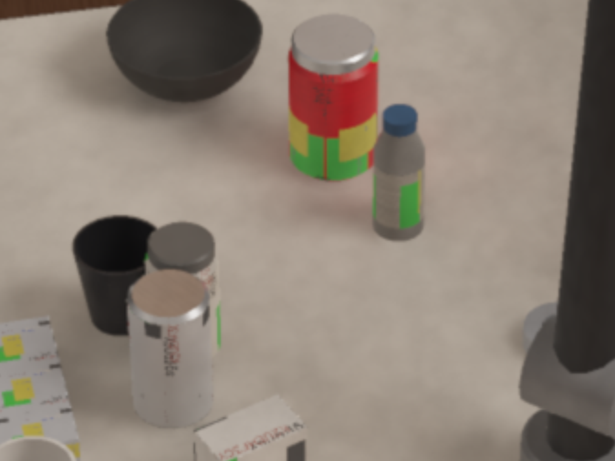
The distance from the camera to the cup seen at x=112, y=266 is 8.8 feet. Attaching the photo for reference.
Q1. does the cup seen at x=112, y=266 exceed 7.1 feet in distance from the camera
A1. Yes

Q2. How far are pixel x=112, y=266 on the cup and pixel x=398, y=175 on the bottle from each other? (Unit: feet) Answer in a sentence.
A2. I get 0.8 feet.

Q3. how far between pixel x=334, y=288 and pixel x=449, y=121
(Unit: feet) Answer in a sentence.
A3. It comes to 0.8 feet.

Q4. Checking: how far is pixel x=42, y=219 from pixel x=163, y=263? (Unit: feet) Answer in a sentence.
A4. It comes to 0.8 feet.

